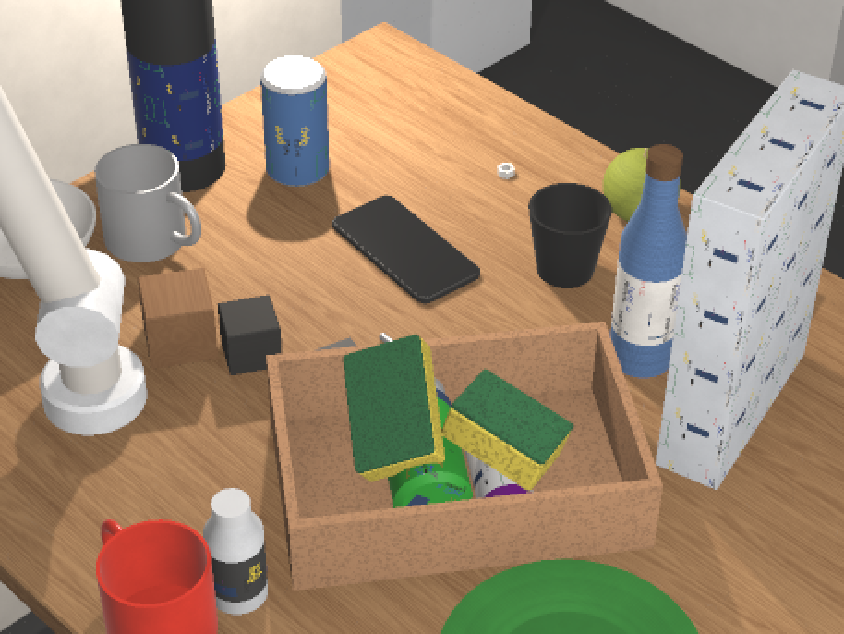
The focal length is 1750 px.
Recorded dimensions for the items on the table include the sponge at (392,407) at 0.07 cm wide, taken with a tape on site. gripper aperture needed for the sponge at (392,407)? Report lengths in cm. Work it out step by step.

0.07 cm can't be right, so I'll go by the picture.
Depth ≈ 143.8 cm
Endpoints: (349, 414), (437, 402)
Span in the image = √((437 - 349)² + (414 - 402)²) = 89 px
Real span = depth × span in the image / focal length = 143.8 × 89 / 1750 = 7.3 cm
